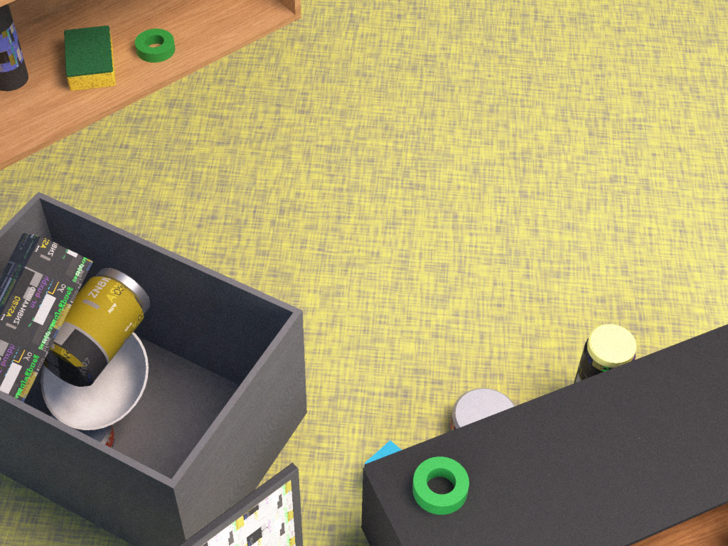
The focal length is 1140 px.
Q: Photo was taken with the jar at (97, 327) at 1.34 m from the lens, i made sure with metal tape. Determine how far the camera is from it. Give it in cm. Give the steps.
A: Depth = 134.0 cm (from the question)
So the depth is 134.0 cm.
